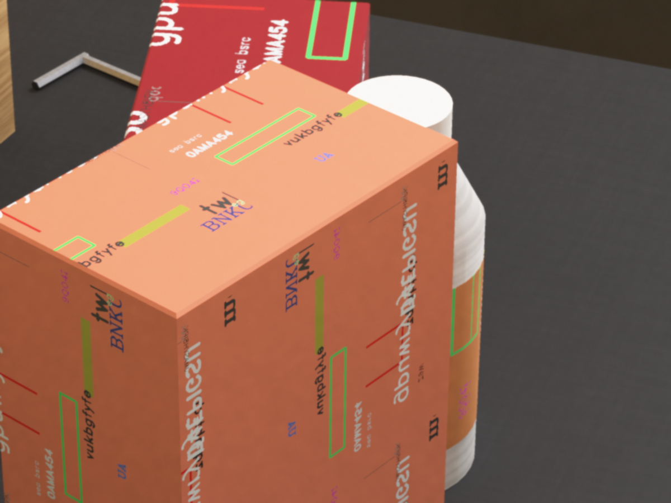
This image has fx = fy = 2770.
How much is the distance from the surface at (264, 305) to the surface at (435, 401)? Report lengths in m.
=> About 0.093 metres.
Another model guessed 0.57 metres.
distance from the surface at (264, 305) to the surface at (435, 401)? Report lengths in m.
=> About 0.093 metres.
